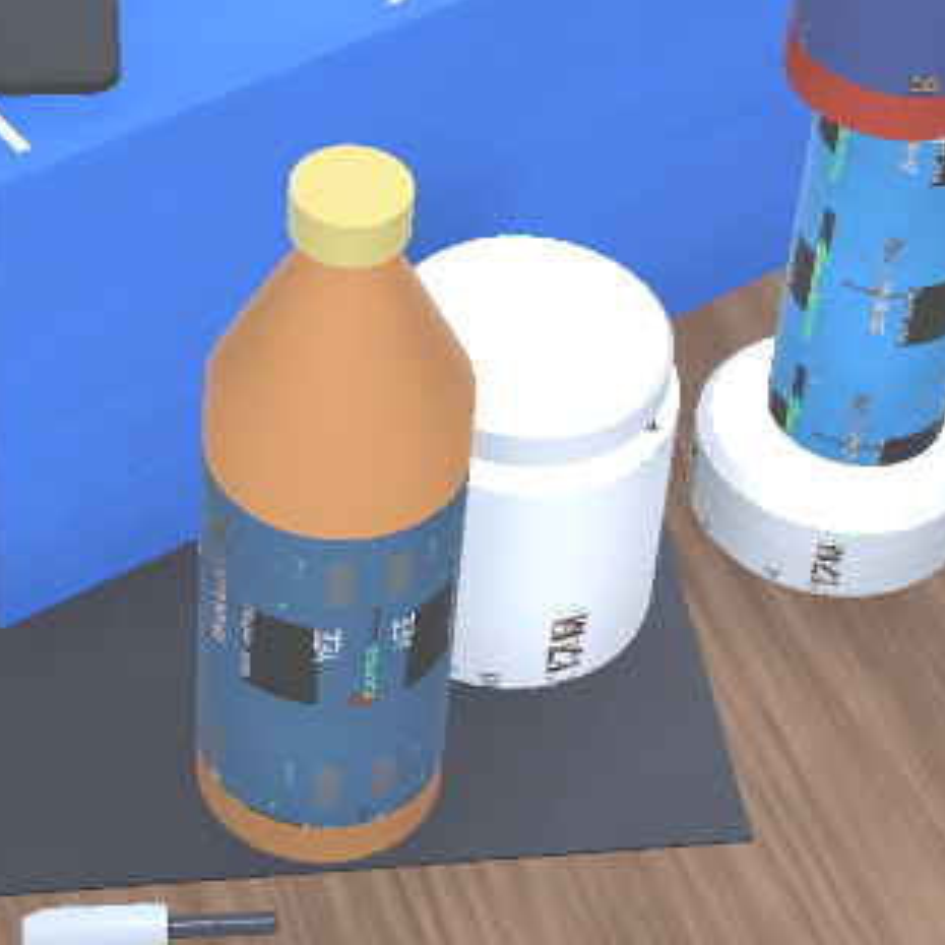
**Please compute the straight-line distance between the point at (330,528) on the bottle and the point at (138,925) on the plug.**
Approximately 13.4 cm

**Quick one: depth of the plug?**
Approximately 89.4 cm

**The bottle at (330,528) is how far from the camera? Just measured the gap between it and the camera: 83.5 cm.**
83.5 cm

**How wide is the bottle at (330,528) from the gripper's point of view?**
Approximately 6.6 cm

